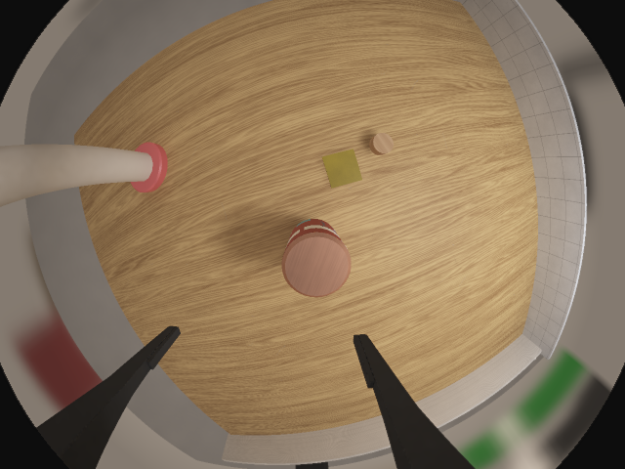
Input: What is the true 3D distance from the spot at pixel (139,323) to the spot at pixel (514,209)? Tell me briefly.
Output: Roughly 926 millimetres in a straight line.
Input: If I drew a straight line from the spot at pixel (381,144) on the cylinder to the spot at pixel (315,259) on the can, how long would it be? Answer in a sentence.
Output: I'd say 194 millimetres.
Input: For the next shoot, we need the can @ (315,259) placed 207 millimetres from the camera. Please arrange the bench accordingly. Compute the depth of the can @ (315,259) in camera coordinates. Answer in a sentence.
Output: It's about 213 millimetres away.
